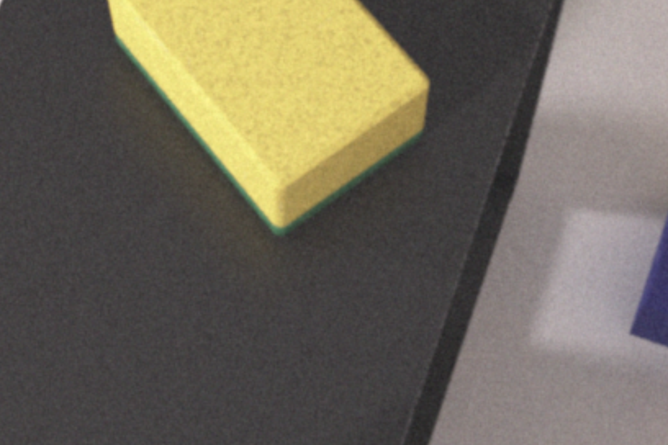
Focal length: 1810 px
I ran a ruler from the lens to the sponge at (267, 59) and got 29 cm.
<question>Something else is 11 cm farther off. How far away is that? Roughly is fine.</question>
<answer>40 cm</answer>
